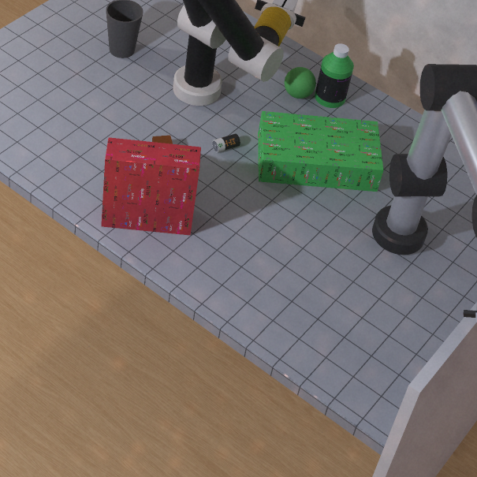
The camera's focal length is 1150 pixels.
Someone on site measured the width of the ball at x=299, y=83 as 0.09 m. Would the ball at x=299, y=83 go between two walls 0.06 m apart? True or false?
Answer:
False.
